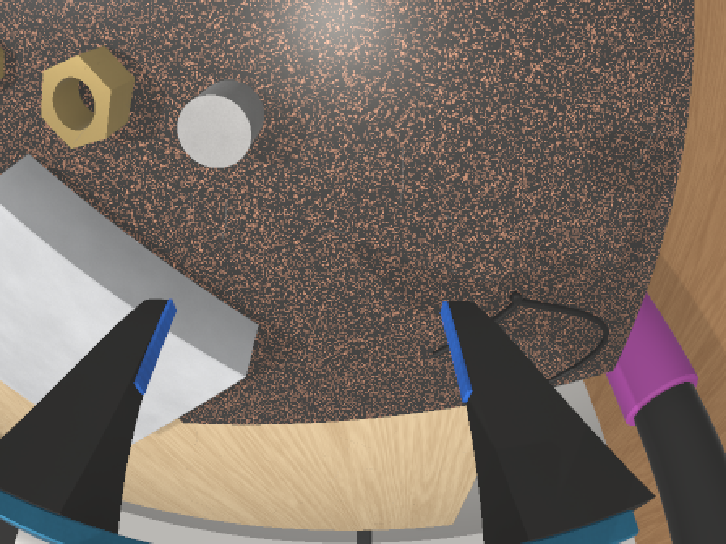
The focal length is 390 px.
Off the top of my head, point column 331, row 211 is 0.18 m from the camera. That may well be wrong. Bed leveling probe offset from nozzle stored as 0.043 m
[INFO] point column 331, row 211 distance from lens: 0.182 m
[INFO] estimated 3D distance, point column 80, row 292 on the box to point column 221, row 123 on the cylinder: 0.119 m
